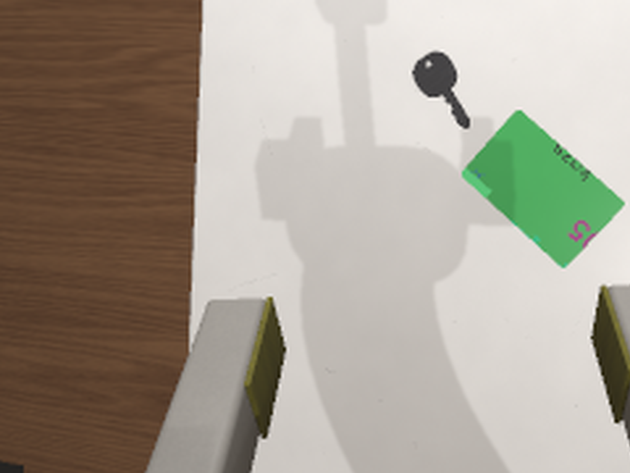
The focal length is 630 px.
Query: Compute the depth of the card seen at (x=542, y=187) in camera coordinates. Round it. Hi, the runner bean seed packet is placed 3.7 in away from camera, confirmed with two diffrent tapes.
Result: Along the camera's viewing axis, the card seen at (x=542, y=187) is 14 in out.
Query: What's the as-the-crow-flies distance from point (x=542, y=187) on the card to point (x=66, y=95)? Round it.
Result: Measured in 3D, the distance from point (x=542, y=187) on the card to point (x=66, y=95) is 49 in.
